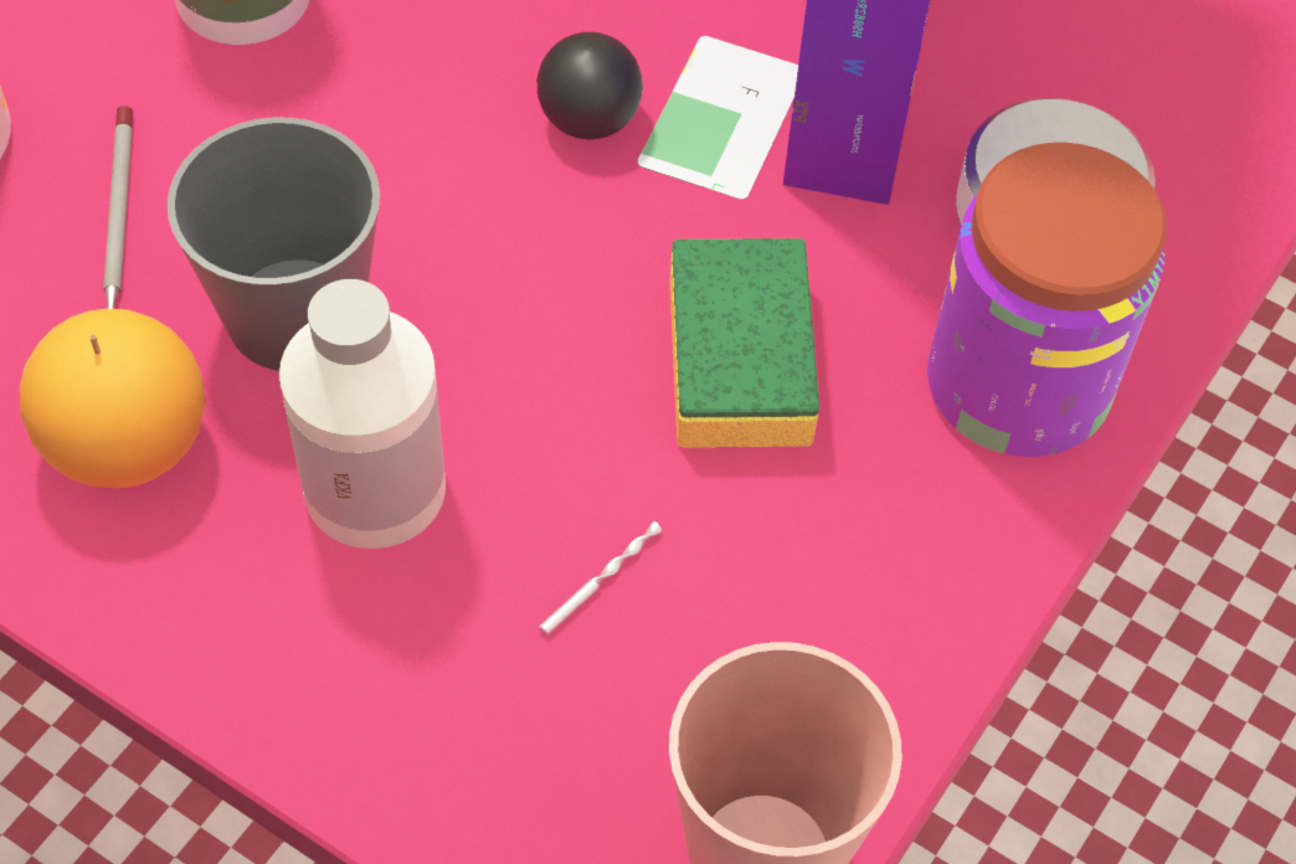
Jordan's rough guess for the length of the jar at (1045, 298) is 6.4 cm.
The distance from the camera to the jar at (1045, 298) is 84.8 cm.
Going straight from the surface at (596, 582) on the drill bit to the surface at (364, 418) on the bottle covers 12.7 cm.
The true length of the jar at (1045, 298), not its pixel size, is 13.6 cm.
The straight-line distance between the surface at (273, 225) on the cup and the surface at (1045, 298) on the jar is 33.9 cm.
